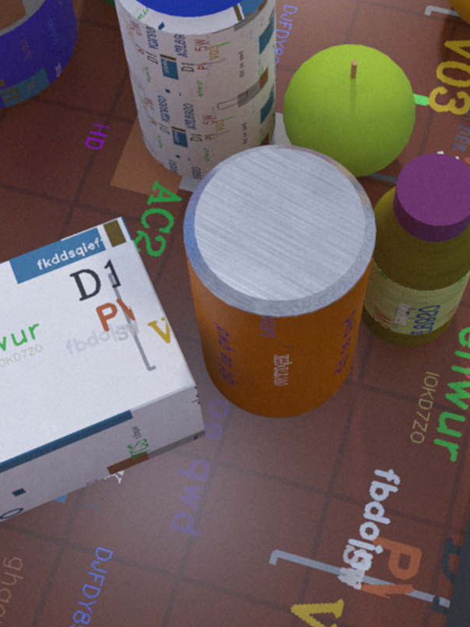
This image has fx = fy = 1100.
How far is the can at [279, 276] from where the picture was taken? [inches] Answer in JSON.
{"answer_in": 14.4}
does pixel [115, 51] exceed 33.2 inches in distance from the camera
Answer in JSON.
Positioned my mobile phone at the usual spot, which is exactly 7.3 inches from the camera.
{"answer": false}
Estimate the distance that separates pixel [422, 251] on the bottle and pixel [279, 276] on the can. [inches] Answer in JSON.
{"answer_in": 2.8}
